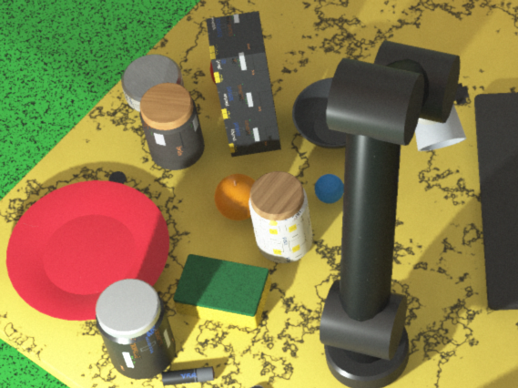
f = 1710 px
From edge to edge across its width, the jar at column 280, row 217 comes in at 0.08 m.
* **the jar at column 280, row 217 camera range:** 2.4 m
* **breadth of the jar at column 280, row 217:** 0.08 m
